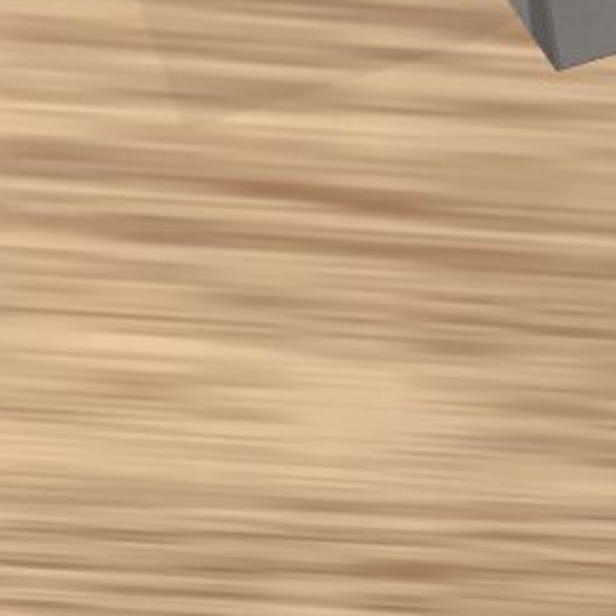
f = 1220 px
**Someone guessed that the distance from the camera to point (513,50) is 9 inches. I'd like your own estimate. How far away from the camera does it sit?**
11.7 inches

